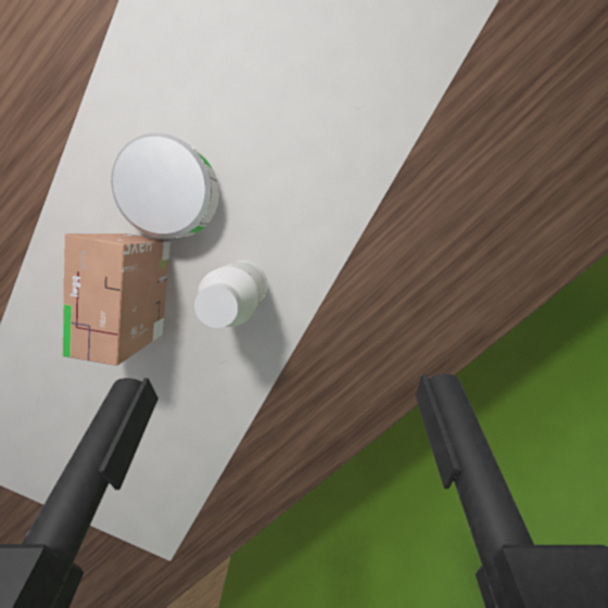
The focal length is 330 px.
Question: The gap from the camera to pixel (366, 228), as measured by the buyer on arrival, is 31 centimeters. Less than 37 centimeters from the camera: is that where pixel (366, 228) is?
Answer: Yes

